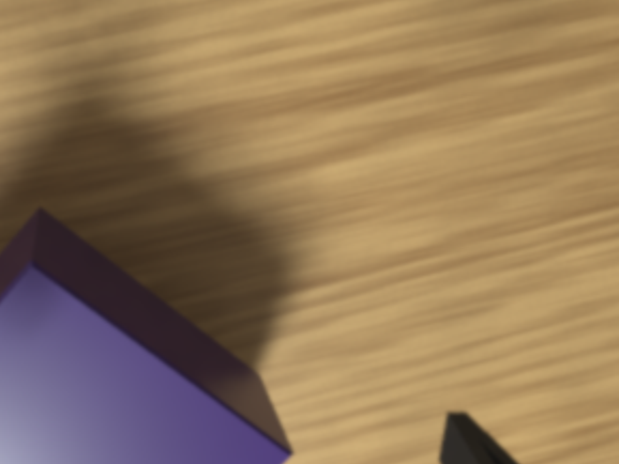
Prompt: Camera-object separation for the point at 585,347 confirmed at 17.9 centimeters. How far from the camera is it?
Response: No need to estimate: it's 17.9 centimeters.

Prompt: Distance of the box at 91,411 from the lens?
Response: Depth: 12.3 centimeters.

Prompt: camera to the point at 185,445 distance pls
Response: It's 12.9 centimeters away.

